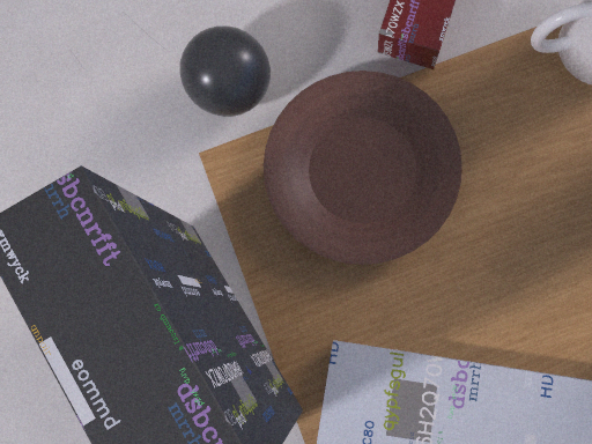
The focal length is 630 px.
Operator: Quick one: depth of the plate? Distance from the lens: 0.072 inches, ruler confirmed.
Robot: That 0.072 inches doesn't fit this picture. I'd estimate 19.6 inches.
